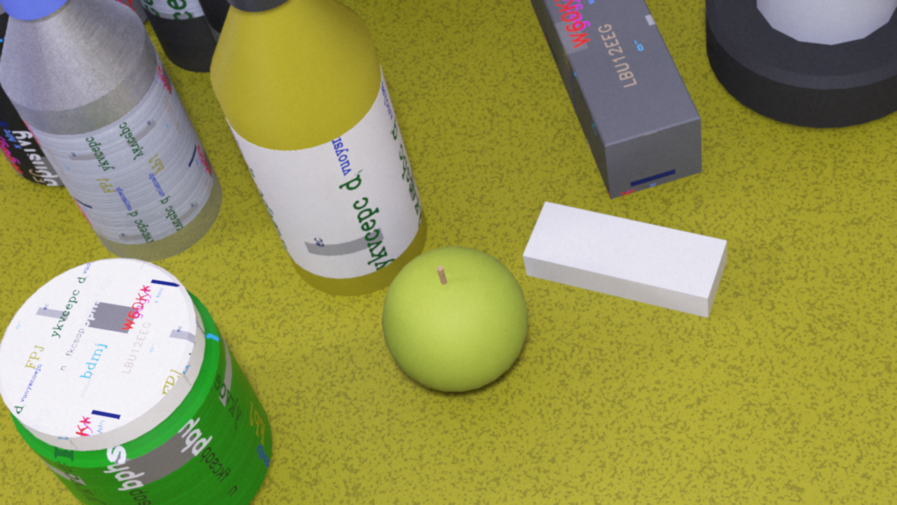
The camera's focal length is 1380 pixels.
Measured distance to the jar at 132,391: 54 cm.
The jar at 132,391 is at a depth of 54 cm.
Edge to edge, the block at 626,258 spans 3.7 cm.
